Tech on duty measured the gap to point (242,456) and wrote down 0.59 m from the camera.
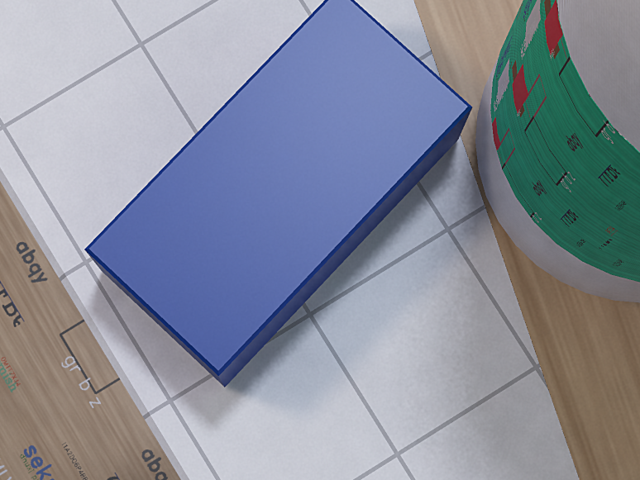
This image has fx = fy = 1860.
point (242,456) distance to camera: 0.59 m
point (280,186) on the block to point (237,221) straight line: 0.017 m
